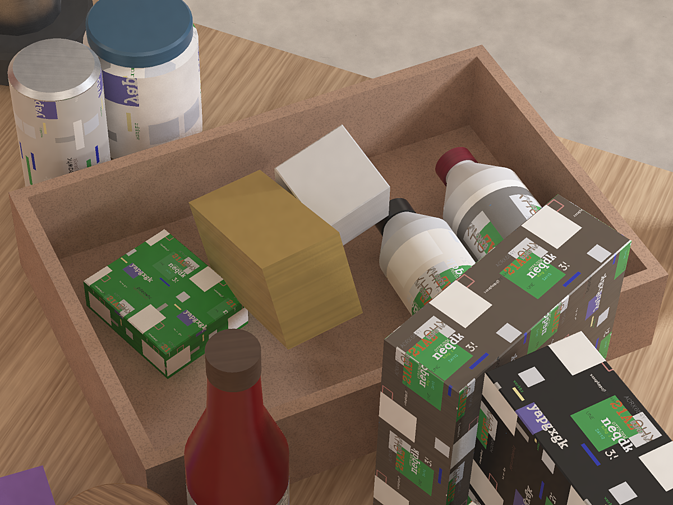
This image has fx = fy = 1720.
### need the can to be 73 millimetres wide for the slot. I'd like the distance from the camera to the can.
1214 millimetres.

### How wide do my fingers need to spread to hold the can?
65 millimetres.

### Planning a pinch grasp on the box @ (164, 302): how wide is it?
80 millimetres.

